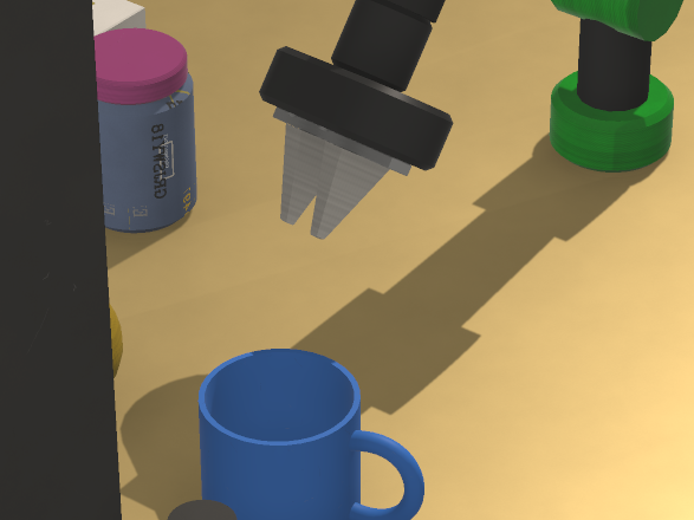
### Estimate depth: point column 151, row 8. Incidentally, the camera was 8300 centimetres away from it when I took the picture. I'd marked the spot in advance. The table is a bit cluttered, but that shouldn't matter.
Roughly 192.8 centimetres. The 8300 centimetres figure must have the wrong number or unit.

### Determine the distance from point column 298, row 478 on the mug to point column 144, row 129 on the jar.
about 30.6 centimetres

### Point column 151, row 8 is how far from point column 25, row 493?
about 74.6 centimetres

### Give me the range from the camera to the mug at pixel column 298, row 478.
about 143.4 centimetres

